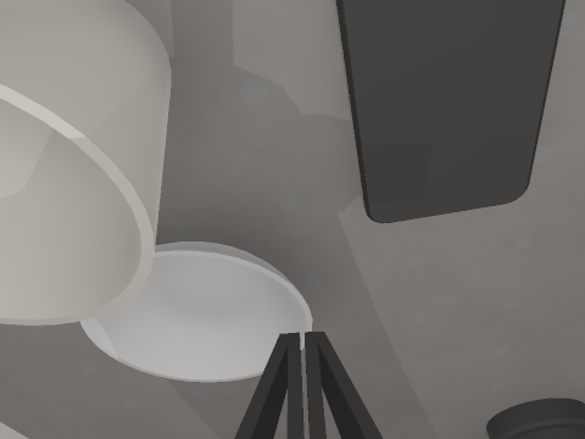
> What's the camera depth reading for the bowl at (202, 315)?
26.5cm.
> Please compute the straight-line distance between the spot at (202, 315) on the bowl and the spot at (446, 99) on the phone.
18.3cm.
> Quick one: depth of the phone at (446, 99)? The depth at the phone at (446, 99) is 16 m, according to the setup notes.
It looks closer to 16.5cm, so I'd double-check that 16 m.
